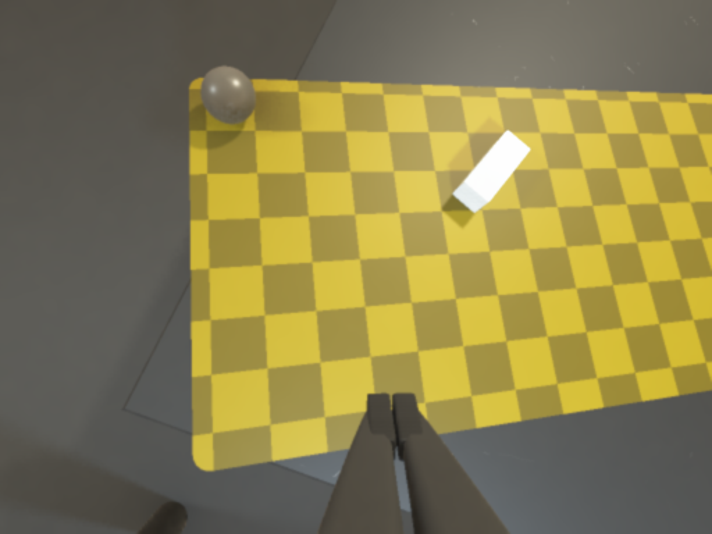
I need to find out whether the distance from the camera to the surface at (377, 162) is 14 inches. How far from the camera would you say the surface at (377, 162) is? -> 12.2 inches
